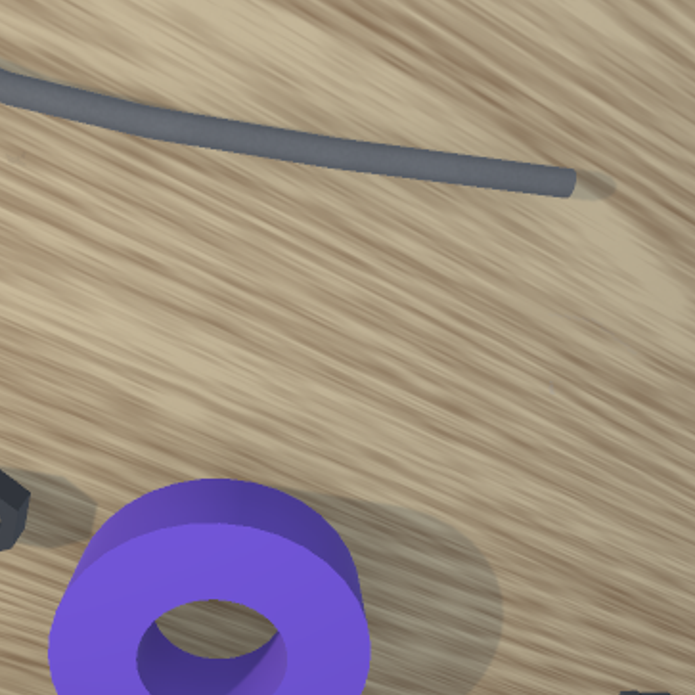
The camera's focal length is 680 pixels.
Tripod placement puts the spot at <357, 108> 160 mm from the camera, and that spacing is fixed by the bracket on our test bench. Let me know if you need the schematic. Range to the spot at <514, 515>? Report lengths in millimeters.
about 195 mm

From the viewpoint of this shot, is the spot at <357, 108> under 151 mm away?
no

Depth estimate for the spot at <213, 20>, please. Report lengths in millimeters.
about 152 mm

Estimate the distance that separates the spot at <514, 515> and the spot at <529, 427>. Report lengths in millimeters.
about 28 mm

